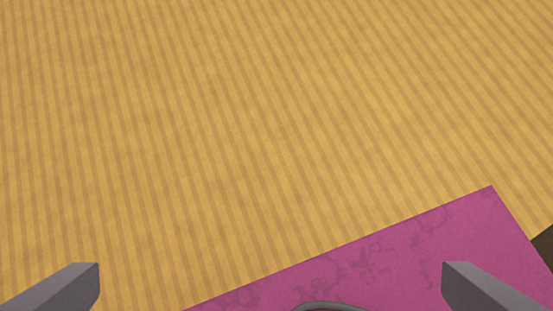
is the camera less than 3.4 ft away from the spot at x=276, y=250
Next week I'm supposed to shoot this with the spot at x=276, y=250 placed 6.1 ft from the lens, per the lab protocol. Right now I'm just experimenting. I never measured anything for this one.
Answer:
nope
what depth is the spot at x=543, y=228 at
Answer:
It's 4.1 ft away.
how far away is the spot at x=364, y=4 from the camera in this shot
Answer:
Estimated at 5.5 ft.
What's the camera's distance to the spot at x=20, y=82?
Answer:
About 5.6 ft.
